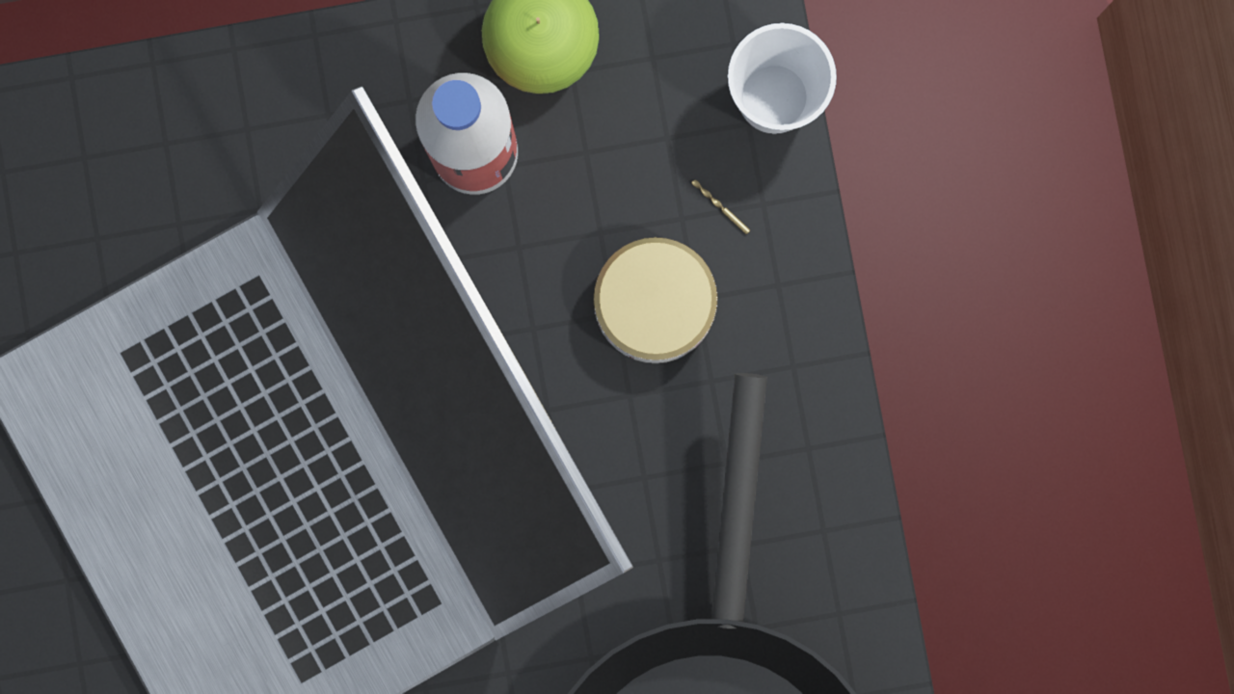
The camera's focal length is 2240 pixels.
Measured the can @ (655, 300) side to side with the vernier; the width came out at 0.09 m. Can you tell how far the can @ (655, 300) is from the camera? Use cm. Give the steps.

True size = 9.0 cm (your figure)
Opposite edges: (611, 256), (698, 343)
Apparent size = sqrt((698 - 611)^2 + (343 - 256)^2) = 123 px
Distance = focal length * true size / apparent size = 2240 * 9.0 / 123 = 163.9 cm
